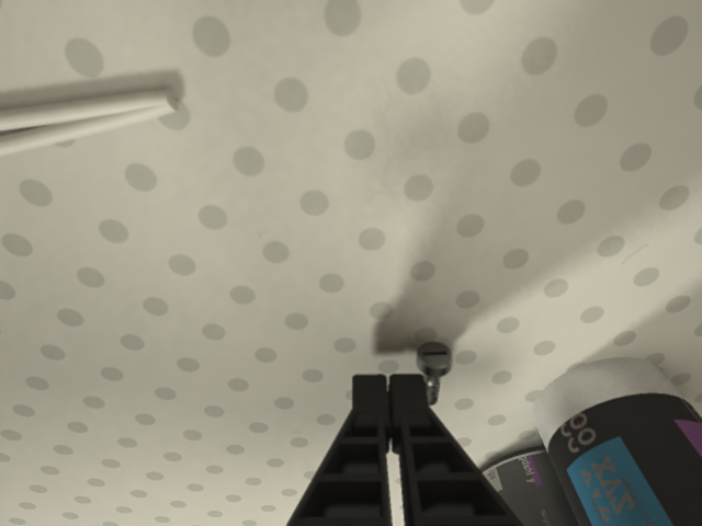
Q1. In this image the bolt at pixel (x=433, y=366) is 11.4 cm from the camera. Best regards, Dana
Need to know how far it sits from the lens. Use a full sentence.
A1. The depth of the bolt at pixel (x=433, y=366) is 11.4 cm.

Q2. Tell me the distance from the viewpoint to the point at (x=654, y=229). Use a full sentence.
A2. The camera sees the point at (x=654, y=229) at a depth of 10.2 cm.

